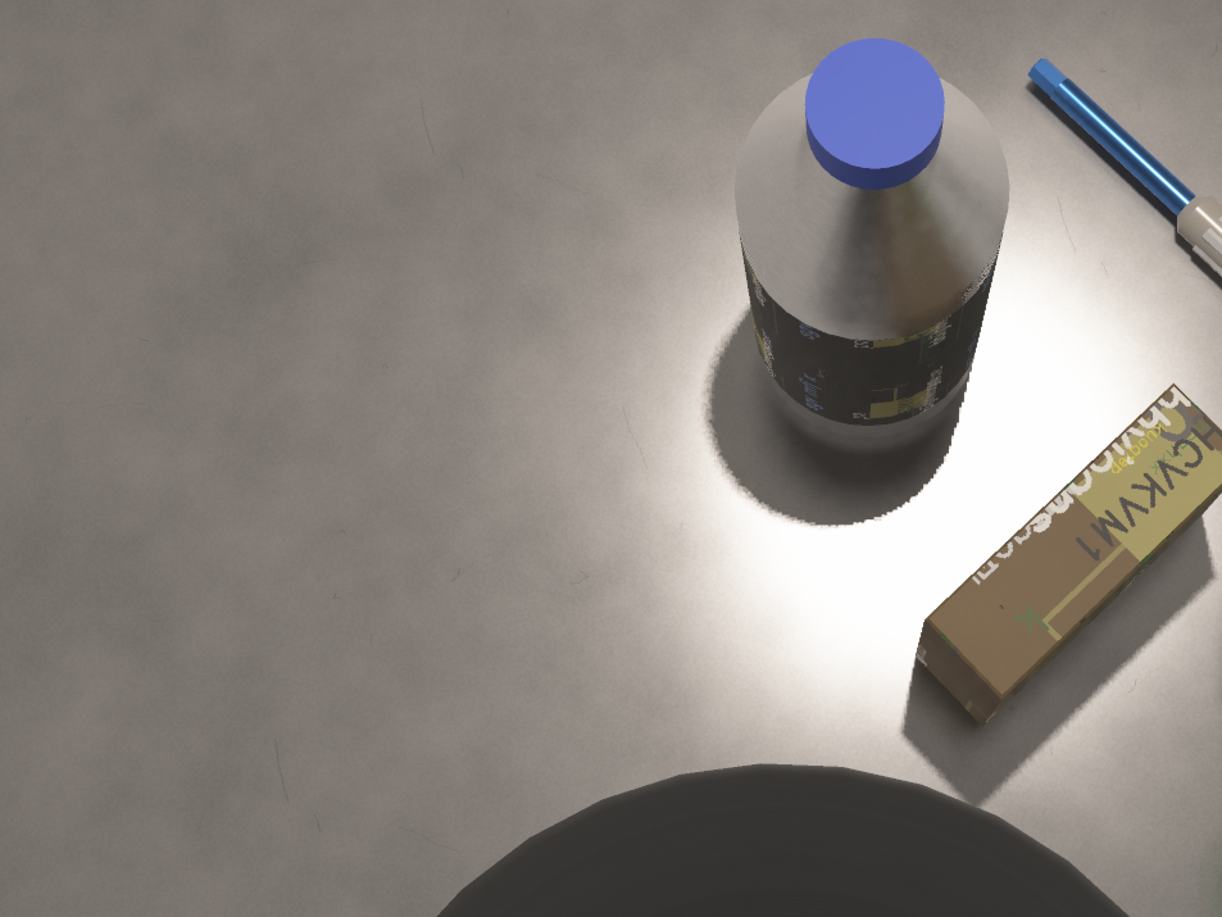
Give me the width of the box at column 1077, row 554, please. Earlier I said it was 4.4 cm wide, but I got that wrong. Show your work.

Distance ≈ 51.4 cm
Edge pixels: (1038, 512), (1118, 594)
Size in pixels = √((1118 - 1038)² + (594 - 512)²) = 115 px
Focal length ≈ 2040 px
Actual size = distance · size in pixels / focal length = 51.4 · 115 / 2040 = 2.9 cm
